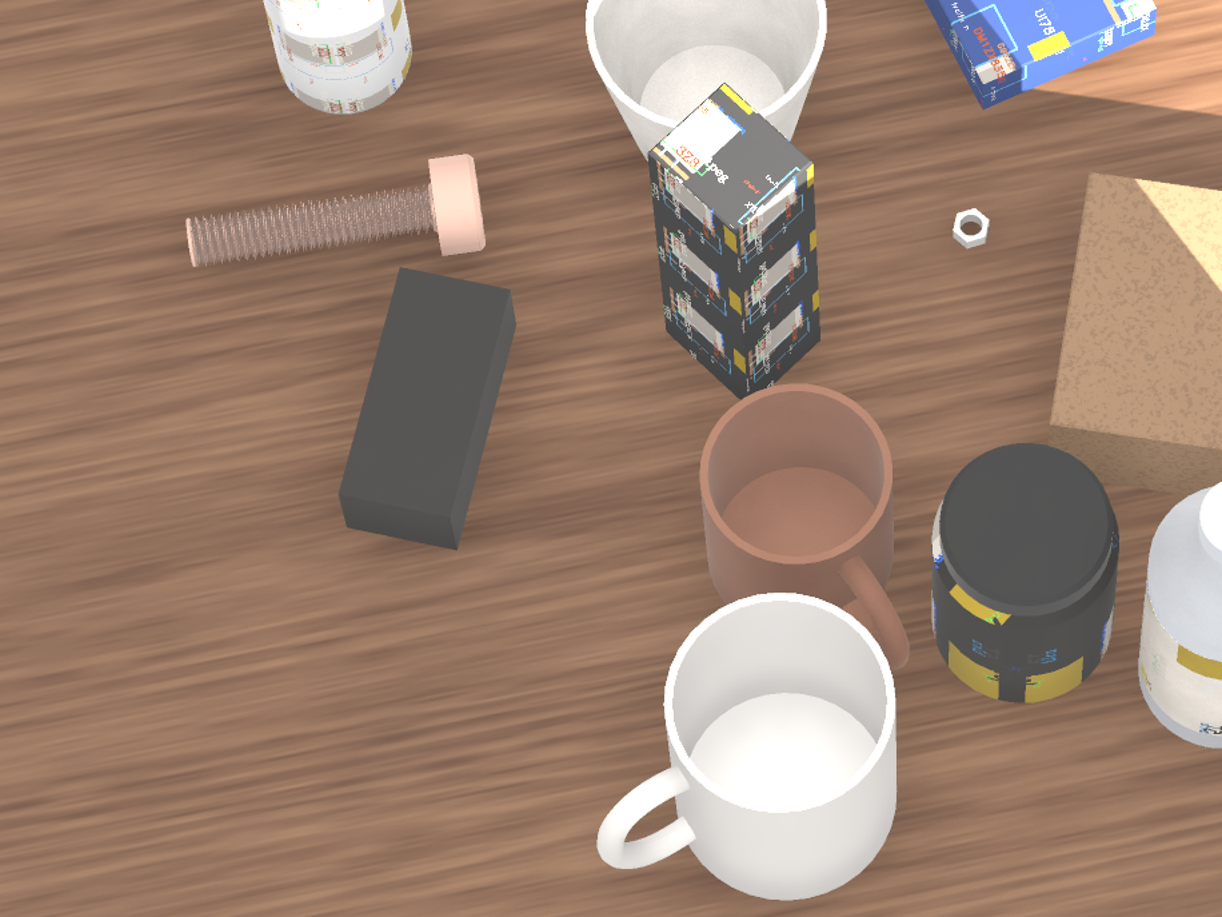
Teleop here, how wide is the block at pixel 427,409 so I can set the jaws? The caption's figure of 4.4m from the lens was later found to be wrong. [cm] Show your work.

Distance from the camera ≈ 231.4 cm
Edge pixels: (366, 392), (489, 424)
Apparent span = √((489 − 366)² + (424 − 392)²) = 127 px
Focal length ≈ 6070 px
Physical span = distance from the camera × apparent span / focal length = 231.4 × 127 / 6070 = 4.8 cm
